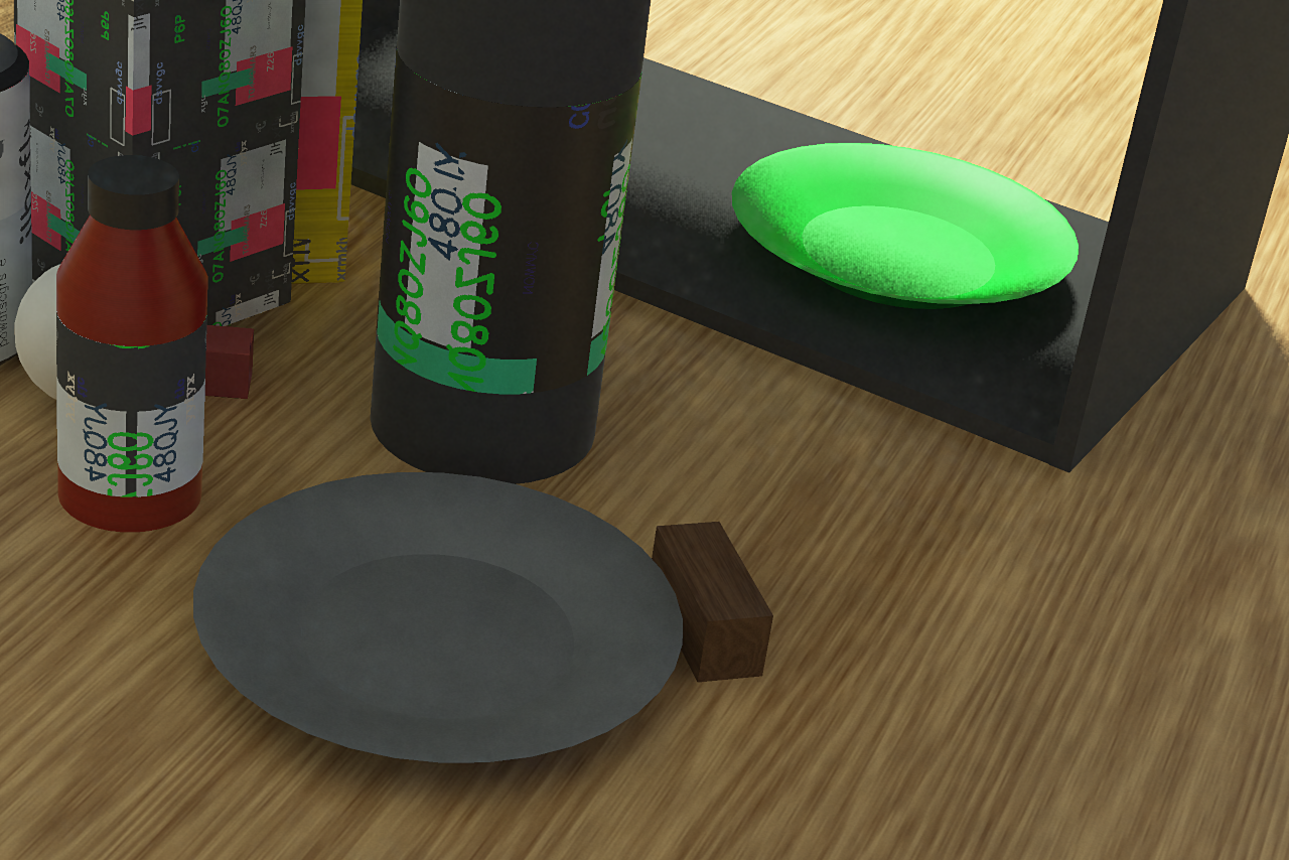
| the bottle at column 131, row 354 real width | 5 cm |
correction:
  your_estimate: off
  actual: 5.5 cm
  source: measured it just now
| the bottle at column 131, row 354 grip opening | 5.5 cm |
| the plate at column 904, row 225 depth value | 121.9 cm |
